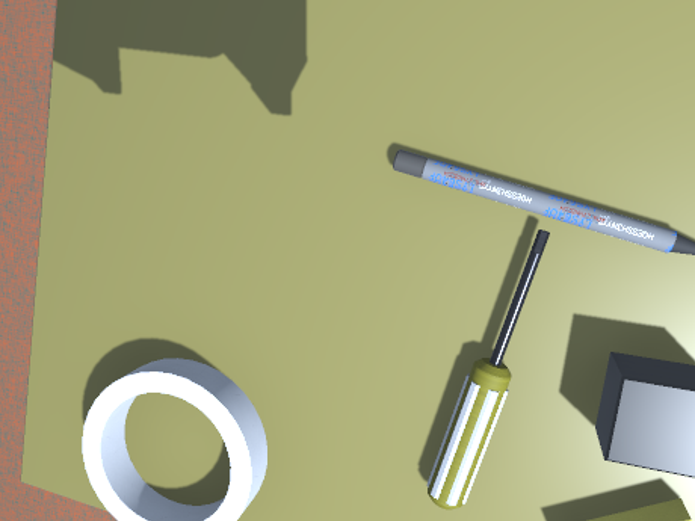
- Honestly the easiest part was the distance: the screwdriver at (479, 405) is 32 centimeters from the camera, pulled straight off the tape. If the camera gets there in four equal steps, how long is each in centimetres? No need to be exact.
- Going by the figure you gave, it's 8 centimeters.
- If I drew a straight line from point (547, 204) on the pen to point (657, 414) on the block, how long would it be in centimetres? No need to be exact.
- Straight line: 10 centimeters.
